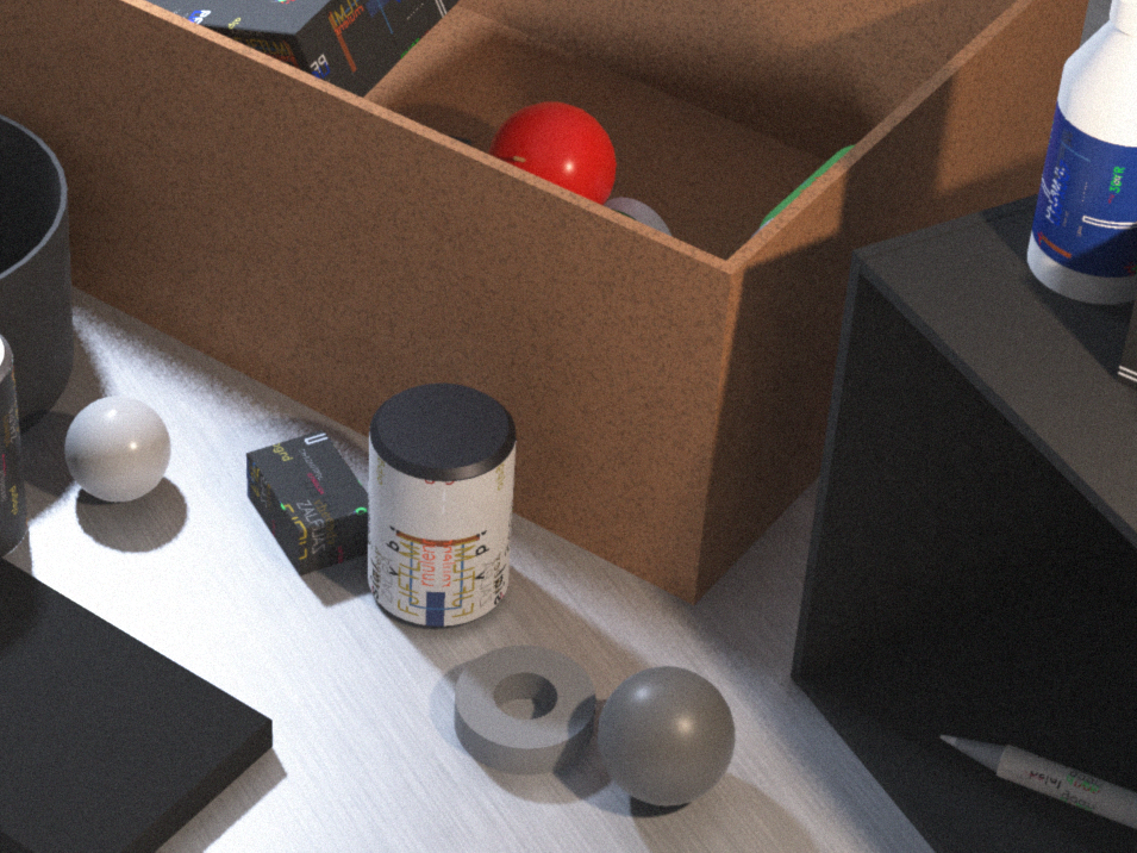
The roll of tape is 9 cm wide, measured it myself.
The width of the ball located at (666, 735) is 9 cm.
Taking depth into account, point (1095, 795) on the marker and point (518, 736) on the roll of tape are 37 cm apart.
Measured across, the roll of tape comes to 9 cm.
